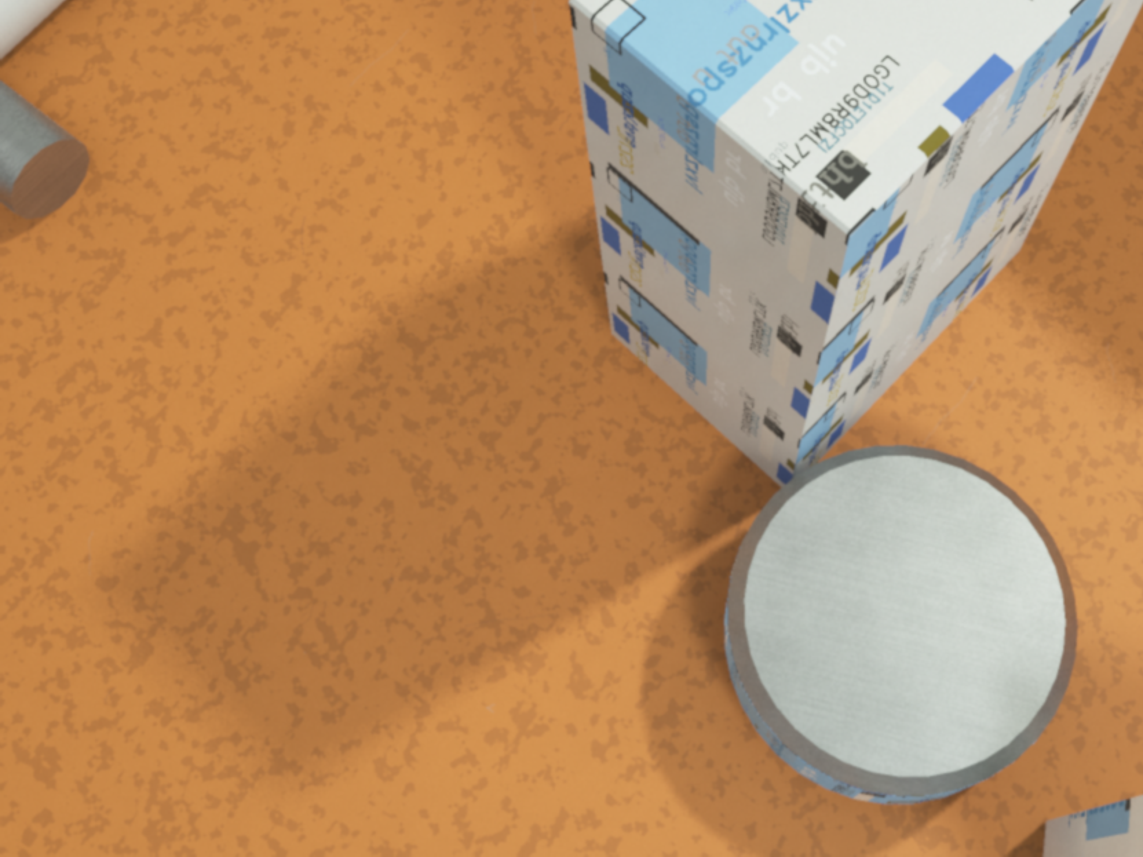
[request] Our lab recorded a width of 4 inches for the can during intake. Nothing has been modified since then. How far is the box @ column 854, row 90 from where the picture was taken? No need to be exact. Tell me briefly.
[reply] The box @ column 854, row 90 is at a depth of 12 inches.
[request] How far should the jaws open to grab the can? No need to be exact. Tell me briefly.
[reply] The width of the can is 4 inches.
